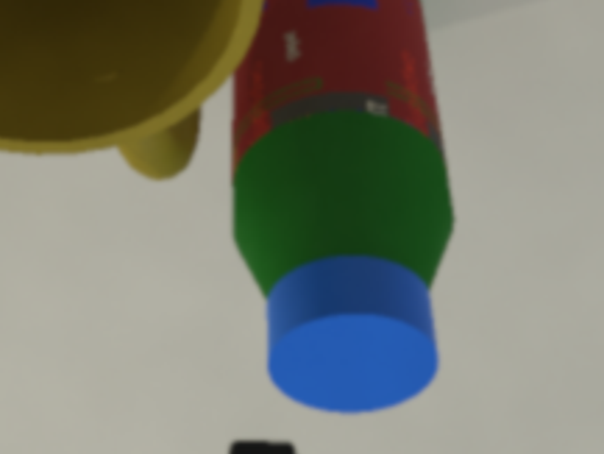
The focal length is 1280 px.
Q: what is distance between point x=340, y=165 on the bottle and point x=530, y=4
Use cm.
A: 9.5cm
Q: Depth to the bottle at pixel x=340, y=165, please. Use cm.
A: 23.9cm
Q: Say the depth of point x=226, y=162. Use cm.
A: 34.8cm
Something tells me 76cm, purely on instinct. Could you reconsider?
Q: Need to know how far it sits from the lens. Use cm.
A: 34.8cm
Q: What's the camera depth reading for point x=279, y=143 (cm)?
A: 24.7cm
